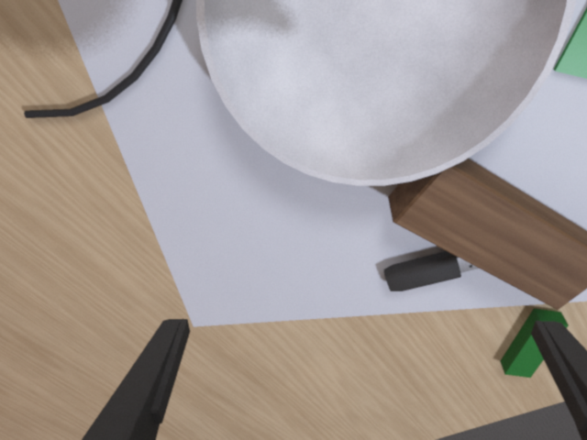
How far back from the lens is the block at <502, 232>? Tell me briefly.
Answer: Approximately 0.222 m.
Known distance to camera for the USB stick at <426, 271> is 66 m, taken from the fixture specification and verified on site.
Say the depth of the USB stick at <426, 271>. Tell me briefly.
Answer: It looks closer to 0.259 m, so I'd double-check that 66 m.
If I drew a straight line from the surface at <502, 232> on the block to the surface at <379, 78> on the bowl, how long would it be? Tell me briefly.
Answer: I'd say 0.095 m.
